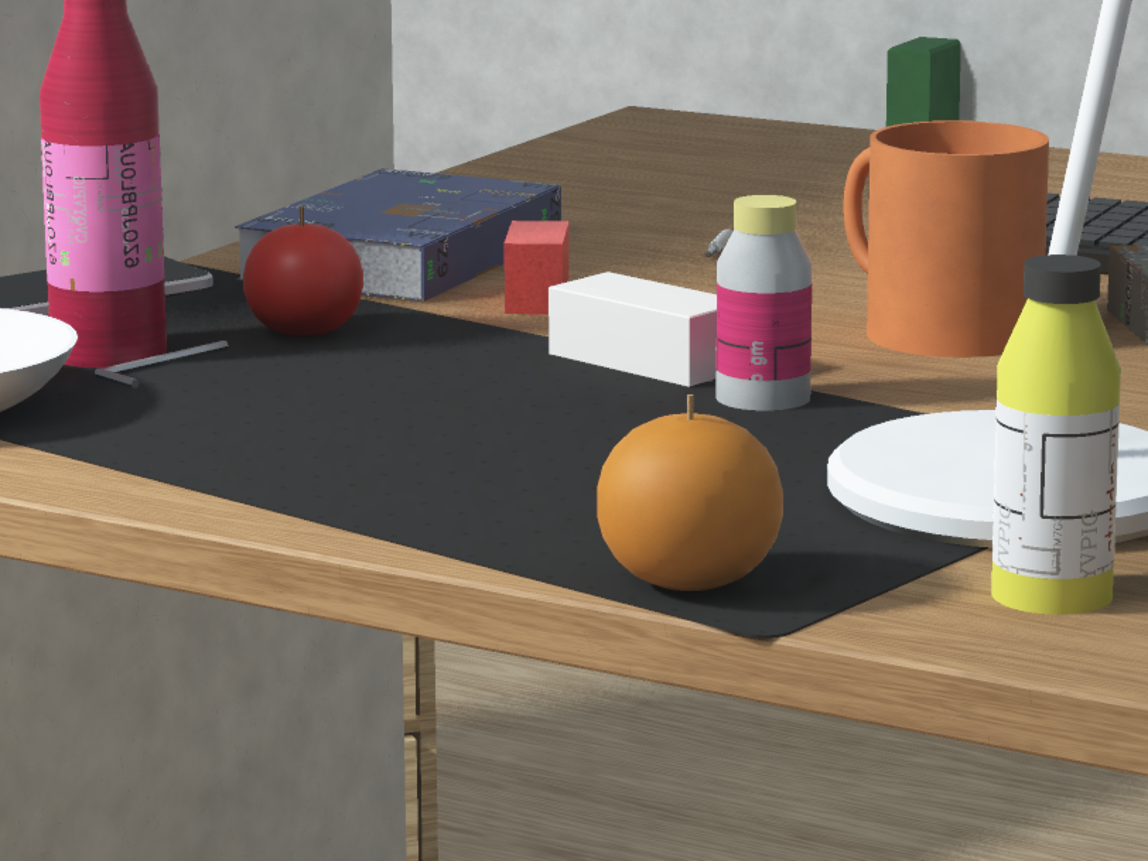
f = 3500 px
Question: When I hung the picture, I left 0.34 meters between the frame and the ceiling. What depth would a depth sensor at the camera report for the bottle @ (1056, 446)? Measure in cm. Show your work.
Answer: True span: about 4.8 cm
Endpoints: (995, 432), (1117, 436)
Span in pixels = sqrt((1117 - 995)^2 + (436 - 432)^2) = 122 px
Depth = focal length * true span / span in pixels = 3500 * 4.8 / 122 = 137.7 cm
